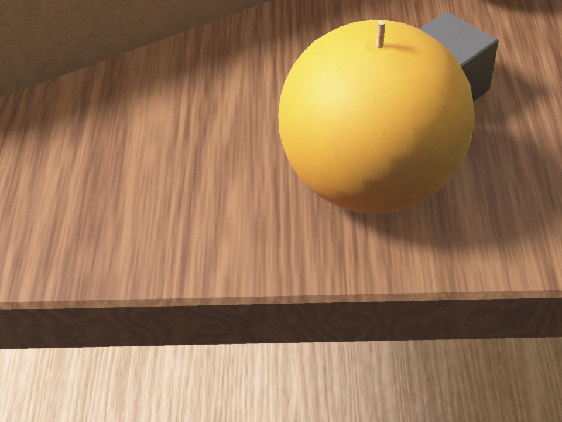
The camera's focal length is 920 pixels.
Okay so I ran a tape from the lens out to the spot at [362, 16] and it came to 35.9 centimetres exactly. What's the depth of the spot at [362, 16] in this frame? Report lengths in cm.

35.9 centimetres

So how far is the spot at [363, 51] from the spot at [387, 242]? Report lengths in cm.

About 6.1 centimetres

